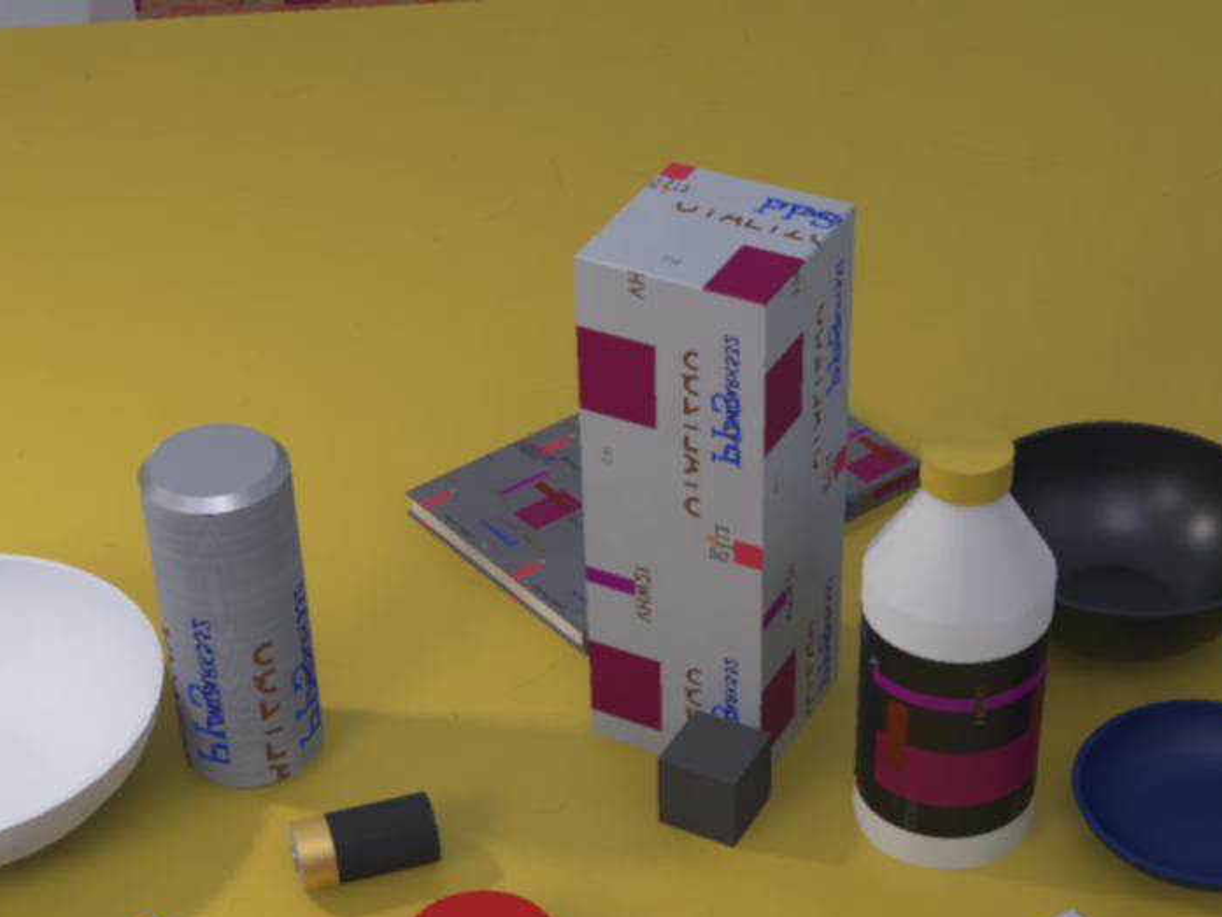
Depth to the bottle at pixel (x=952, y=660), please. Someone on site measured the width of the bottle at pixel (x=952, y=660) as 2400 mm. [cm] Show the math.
2400 mm can't be right, so I'll go by the picture.
Physical size ≈ 6.3 cm
Endpoints: (859, 641), (1046, 650)
Size in the image = √((1046 − 859)² + (650 − 641)²) = 187 px
Focal length ≈ 2640 px
Distance = focal length × physical size ÷ size in the image = 2640 × 6.3 ÷ 187 = 88.9 cm
